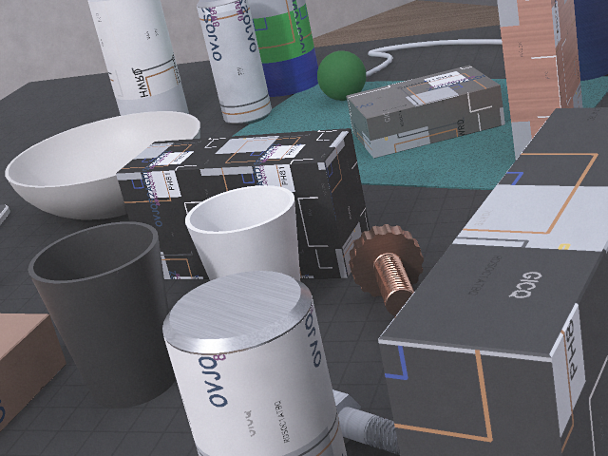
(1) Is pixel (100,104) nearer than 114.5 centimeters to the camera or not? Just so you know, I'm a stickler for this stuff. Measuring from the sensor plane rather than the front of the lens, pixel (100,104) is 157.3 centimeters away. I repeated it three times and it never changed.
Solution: no
